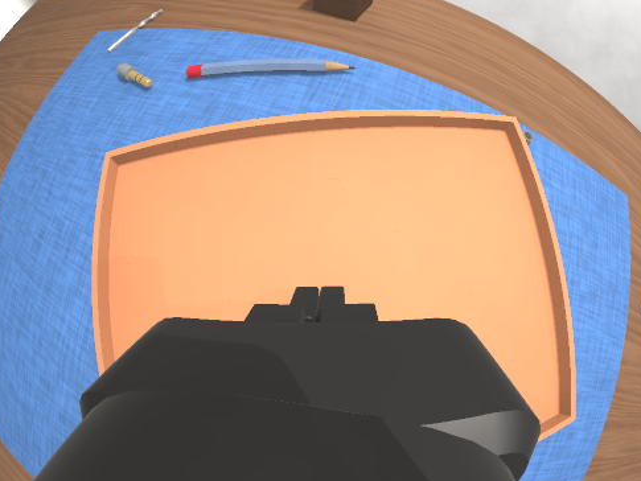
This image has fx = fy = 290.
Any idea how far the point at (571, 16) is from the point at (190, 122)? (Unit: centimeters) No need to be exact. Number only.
55
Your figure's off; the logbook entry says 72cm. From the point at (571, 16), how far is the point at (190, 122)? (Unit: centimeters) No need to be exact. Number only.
72
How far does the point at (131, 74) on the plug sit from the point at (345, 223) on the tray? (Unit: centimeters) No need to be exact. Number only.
26
